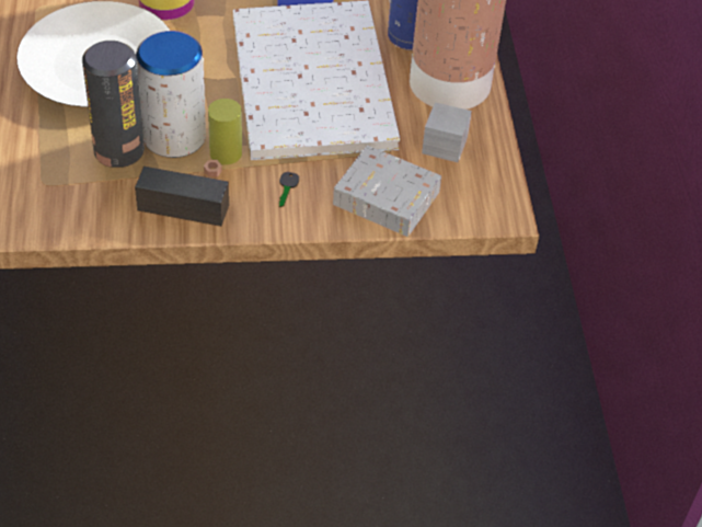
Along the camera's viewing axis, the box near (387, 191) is 136 centimeters out.
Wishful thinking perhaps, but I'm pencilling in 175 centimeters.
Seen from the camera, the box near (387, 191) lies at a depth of 136 centimeters.
